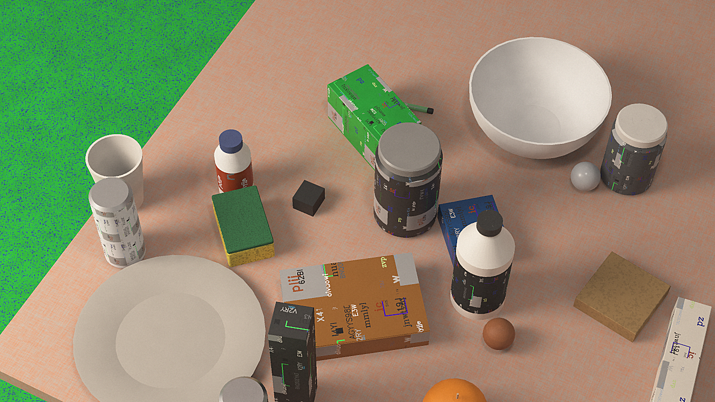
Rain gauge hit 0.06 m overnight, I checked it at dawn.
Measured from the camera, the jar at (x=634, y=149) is 1.6 m away.
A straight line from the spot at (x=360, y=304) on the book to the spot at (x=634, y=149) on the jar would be 0.4 m long.
